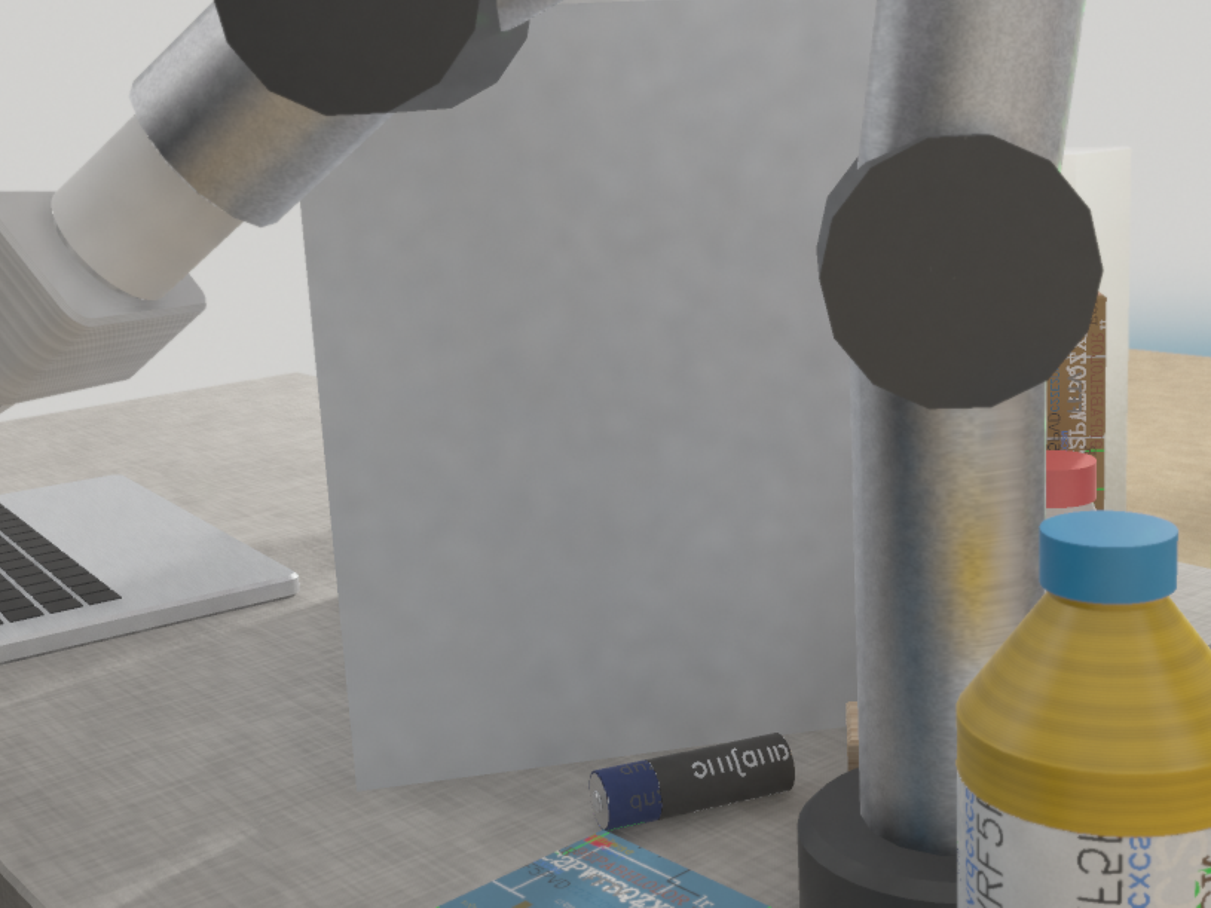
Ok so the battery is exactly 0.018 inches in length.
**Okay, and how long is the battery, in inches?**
That 0.018 inches doesn't fit this picture. I'd estimate 2.9 inches.

